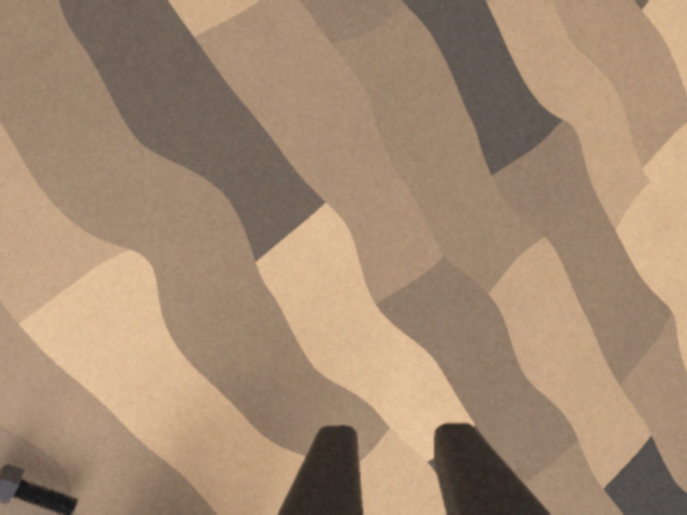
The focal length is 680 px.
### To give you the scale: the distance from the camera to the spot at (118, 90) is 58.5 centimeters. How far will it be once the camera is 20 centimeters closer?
38.5 centimeters

